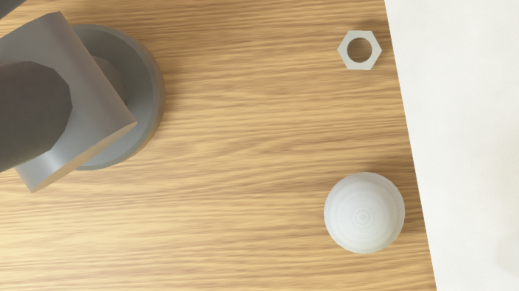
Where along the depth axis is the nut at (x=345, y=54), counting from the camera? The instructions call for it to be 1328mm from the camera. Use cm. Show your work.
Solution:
True span ≈ 3.7 cm
Opposite edges: (337, 49), (382, 51)
Span in pixels = sqrt((382 - 337)^2 + (51 - 49)^2) = 45 px
Focal length ≈ 1360 px
Depth = focal length * true span / span in pixels = 1360 * 3.7 / 45 = 111.8 cm
